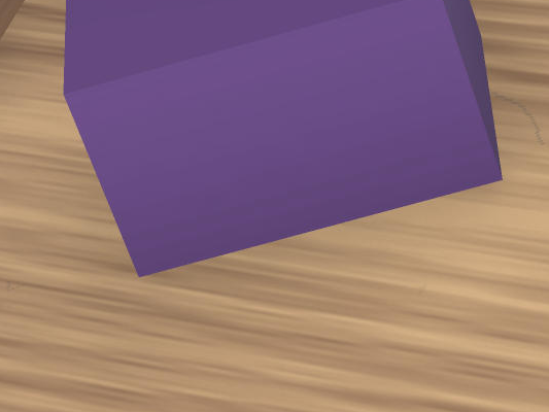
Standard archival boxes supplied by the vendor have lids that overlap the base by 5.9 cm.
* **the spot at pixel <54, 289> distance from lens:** 67.1 cm.
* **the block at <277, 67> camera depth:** 64 cm.
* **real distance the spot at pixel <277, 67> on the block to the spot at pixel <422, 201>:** 4 cm.
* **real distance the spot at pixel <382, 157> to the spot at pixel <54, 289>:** 6.8 cm.
